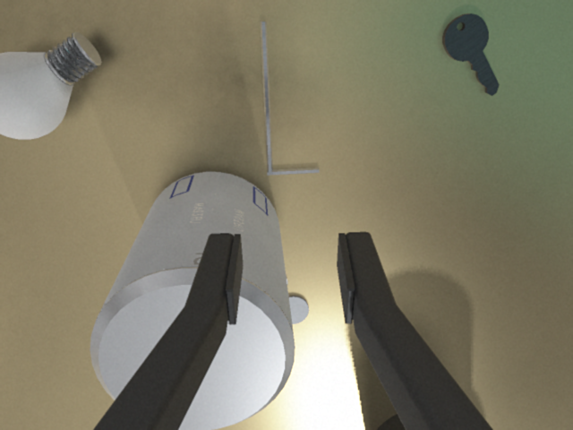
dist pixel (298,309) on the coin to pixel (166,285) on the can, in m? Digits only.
0.149

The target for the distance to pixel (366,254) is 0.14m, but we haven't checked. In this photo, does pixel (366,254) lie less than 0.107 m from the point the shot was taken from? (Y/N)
N

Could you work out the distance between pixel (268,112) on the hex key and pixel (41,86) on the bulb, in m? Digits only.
0.103

